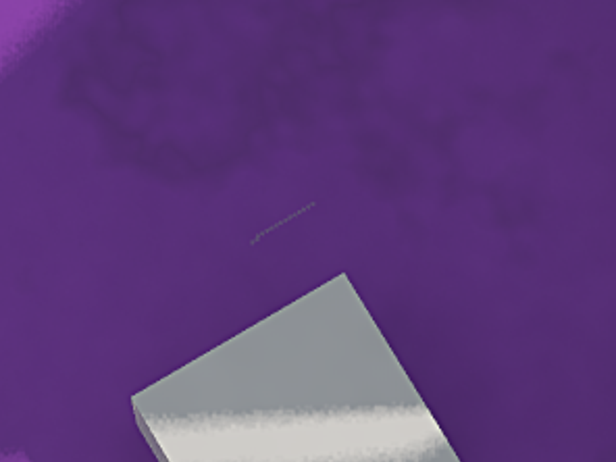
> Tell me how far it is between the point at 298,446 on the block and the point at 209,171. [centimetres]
6 cm
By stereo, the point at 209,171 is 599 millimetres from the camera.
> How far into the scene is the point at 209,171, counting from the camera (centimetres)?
59.9 cm
